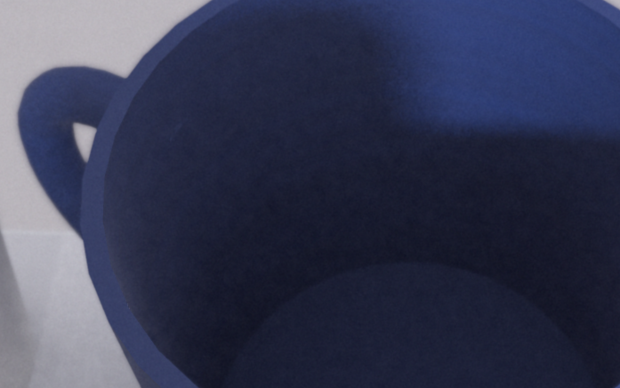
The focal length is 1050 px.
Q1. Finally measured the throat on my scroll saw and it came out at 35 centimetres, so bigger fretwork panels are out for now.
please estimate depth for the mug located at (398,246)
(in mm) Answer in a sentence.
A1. The mug located at (398,246) is at a depth of 241 millimeters.

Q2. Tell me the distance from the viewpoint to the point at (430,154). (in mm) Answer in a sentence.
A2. The point at (430,154) has a depth from the camera of 211 millimeters.

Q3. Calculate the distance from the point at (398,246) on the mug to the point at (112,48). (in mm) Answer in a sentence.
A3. Between the point at (398,246) on the mug and the point at (112,48), the distance is 1054 millimeters.

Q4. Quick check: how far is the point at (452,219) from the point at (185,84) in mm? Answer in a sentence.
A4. The vector from the point at (452,219) to the point at (185,84) has a length of 82 millimeters.

